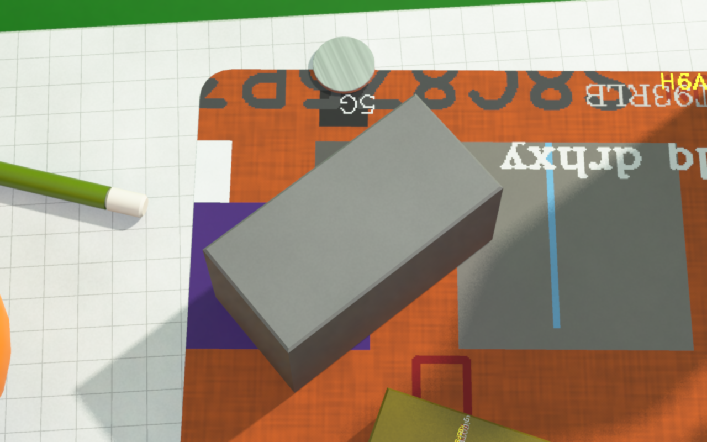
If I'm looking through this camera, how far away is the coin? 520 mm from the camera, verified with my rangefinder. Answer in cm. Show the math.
Distance ≈ 52.0 cm (given)
No estimate is needed, so the answer is 52.0 cm.
